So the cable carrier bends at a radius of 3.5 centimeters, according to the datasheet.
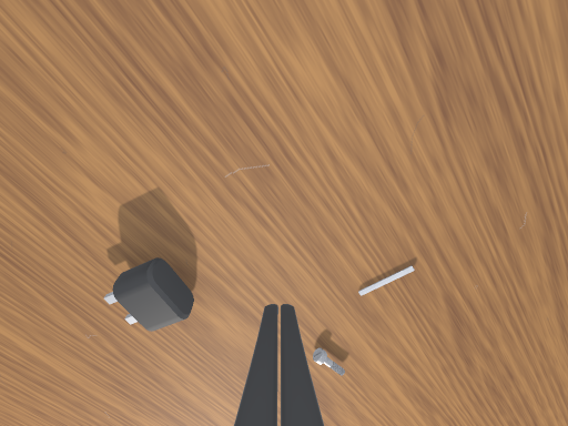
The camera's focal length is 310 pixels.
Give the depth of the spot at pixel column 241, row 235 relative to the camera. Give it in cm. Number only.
20.3

